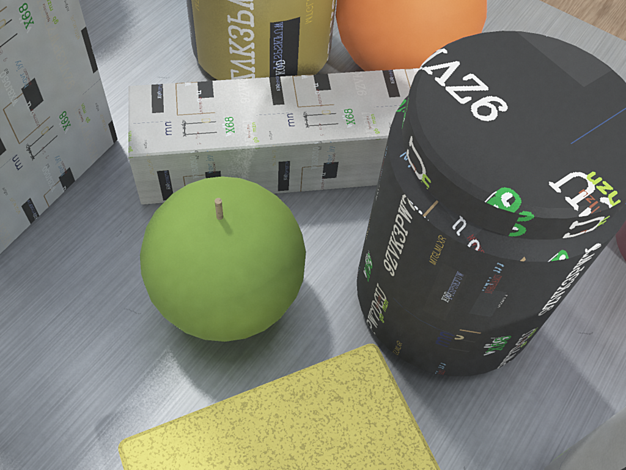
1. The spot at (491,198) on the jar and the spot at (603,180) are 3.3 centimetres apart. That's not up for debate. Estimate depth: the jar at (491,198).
18.9 centimetres.
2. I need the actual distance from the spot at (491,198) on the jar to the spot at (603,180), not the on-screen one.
3.3 centimetres.
